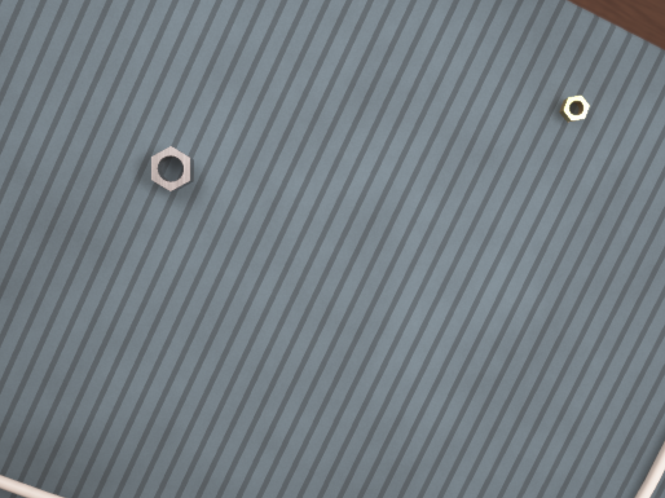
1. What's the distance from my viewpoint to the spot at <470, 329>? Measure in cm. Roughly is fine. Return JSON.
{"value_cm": 27}
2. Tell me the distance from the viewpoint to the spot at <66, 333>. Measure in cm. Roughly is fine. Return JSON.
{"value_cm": 26}
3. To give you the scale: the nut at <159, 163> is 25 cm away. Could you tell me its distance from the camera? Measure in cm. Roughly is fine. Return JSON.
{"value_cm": 25}
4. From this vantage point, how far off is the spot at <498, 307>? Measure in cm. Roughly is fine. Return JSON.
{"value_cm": 27}
